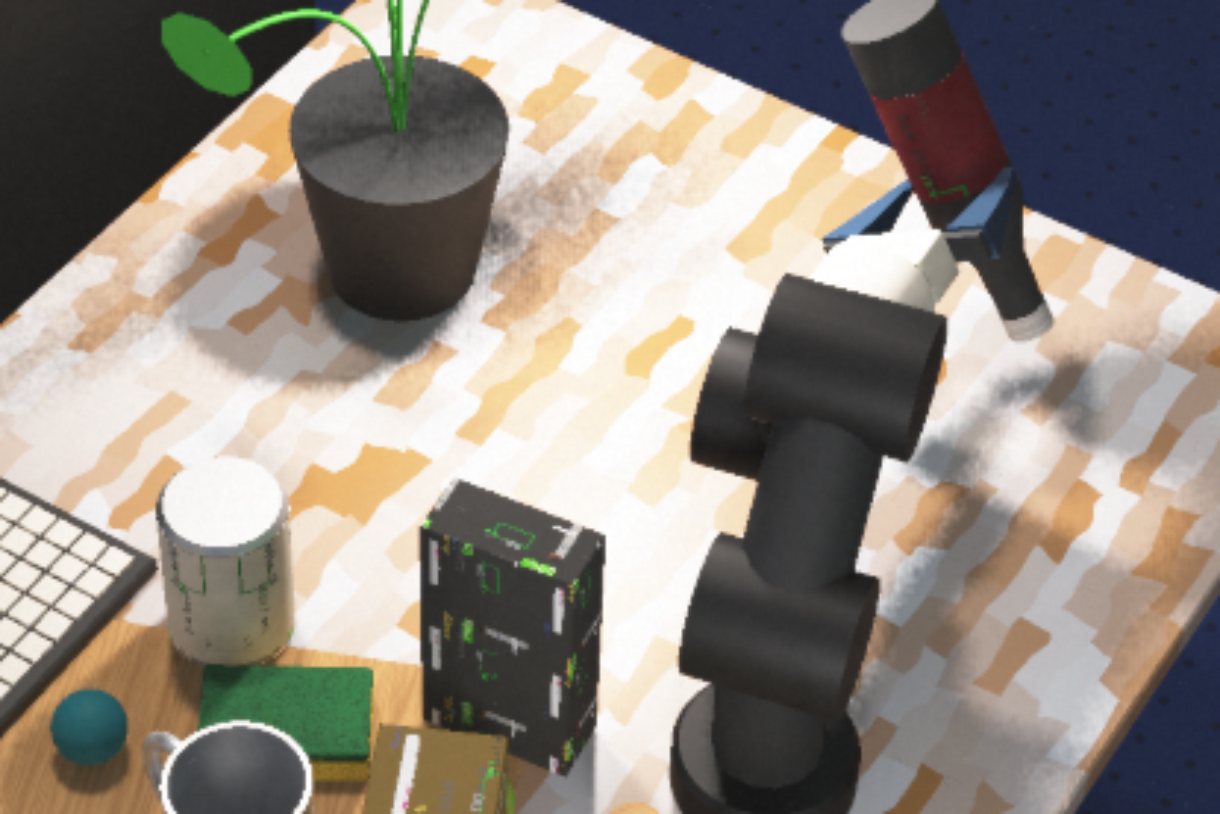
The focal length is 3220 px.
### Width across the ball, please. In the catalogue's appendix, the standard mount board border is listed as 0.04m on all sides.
around 0.04m

